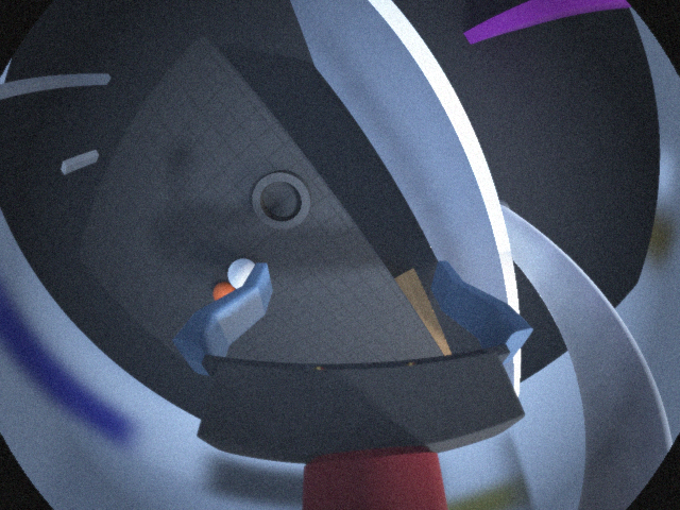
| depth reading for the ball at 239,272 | 44 cm |
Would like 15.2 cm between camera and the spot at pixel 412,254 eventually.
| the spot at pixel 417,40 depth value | 15.3 cm |
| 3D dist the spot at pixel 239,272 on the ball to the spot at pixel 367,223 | 103.2 cm |
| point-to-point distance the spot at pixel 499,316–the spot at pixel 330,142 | 121.7 cm |
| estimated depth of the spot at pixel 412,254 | 149.9 cm |
